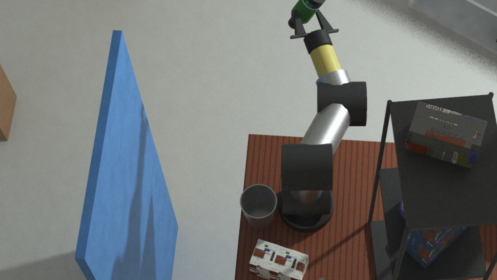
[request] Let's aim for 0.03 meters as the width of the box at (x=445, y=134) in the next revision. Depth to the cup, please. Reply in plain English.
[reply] Seen from the camera, the cup lies at a depth of 2.58 meters.
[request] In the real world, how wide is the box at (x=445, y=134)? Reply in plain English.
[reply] The box at (x=445, y=134) measures 0.13 meters across.
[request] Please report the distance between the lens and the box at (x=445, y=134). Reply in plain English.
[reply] The distance between the lens and the box at (x=445, y=134) is 1.88 meters.
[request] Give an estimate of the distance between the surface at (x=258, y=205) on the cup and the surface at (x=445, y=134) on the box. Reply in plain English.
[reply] The vector from the surface at (x=258, y=205) on the cup to the surface at (x=445, y=134) on the box has a length of 0.8 meters.
